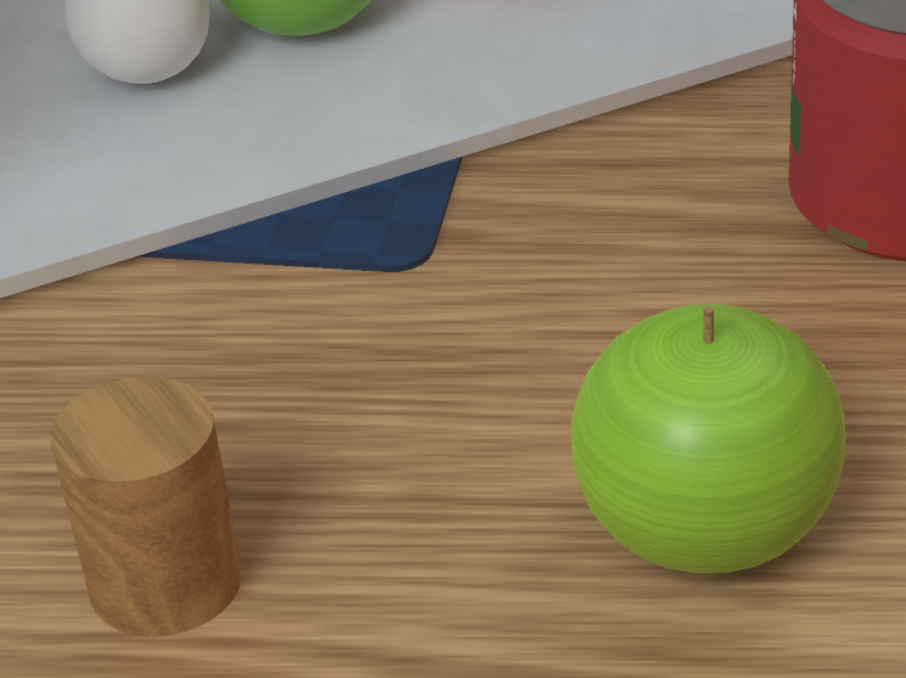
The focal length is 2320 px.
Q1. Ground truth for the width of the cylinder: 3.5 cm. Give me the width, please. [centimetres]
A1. 3.5 centimetres, going by the figure you gave.

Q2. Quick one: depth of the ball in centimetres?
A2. Depth: 67.8 centimetres.

